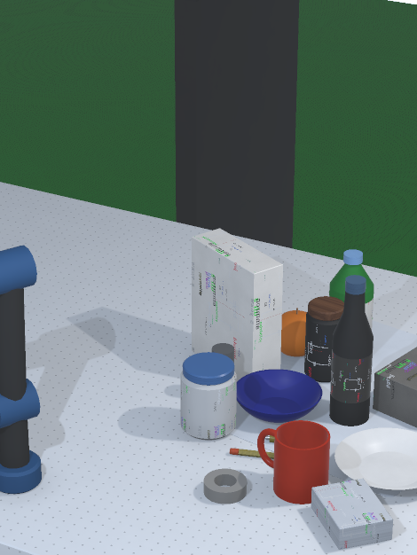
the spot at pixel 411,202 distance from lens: 5.26 m
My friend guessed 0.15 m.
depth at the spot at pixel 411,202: 5.26 m
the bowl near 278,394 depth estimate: 2.56 m
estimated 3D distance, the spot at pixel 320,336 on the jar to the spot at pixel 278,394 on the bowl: 0.11 m
